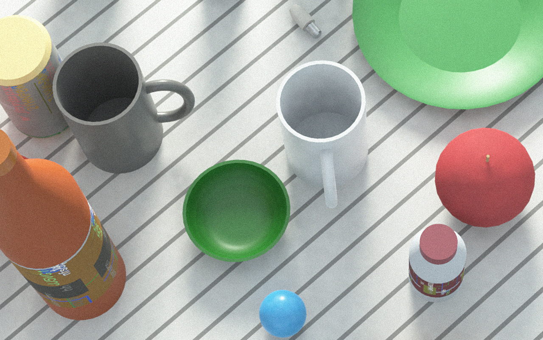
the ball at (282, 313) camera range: 1148 millimetres
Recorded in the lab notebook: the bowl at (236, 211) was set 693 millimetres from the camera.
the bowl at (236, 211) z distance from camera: 693 millimetres
